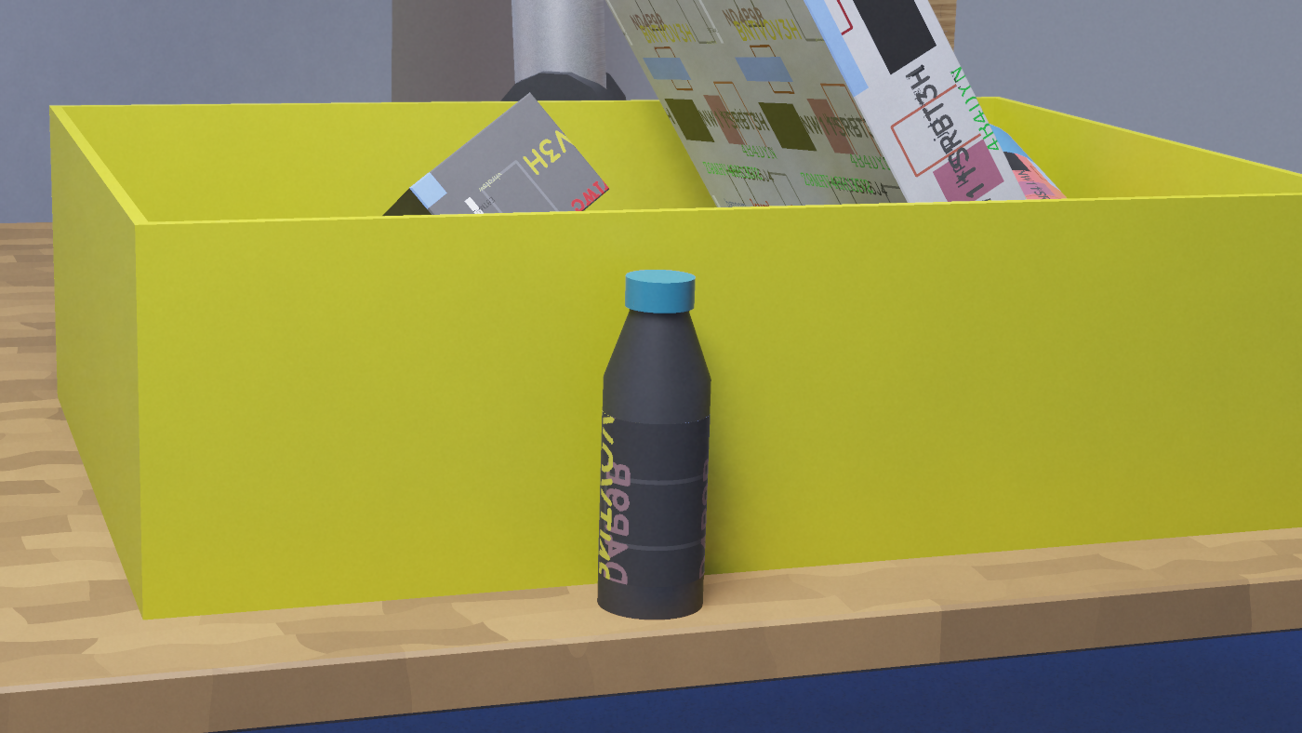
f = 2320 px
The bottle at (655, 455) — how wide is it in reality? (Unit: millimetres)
About 46mm.
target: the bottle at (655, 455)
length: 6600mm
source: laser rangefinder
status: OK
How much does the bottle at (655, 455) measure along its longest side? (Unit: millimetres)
It looks closer to 151mm, so I'd double-check that 6600mm.
